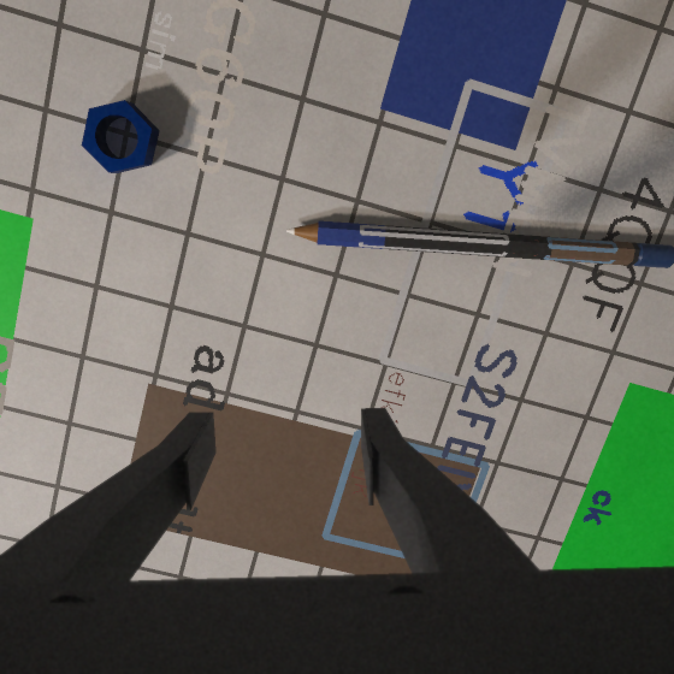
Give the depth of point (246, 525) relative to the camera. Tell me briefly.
About 9.3 inches from the camera.
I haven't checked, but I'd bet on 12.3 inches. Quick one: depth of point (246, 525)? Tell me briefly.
9.3 inches or so.
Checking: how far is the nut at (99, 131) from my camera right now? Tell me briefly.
About 7.7 inches.
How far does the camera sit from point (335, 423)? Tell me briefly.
I'd estimate 9 inches.
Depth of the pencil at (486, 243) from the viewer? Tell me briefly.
The depth is 8.1 inches.
